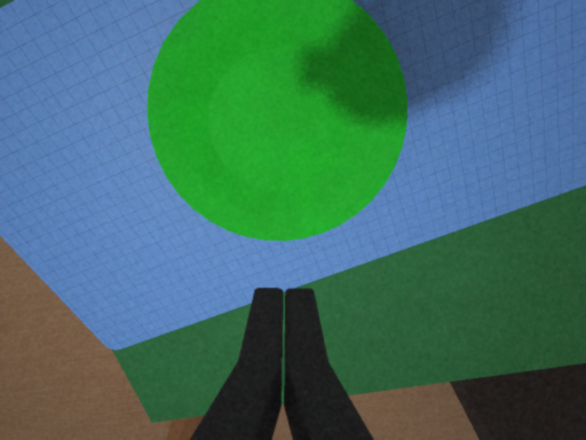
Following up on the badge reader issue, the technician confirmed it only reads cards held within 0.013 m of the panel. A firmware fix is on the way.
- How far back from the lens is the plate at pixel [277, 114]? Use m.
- 0.328 m
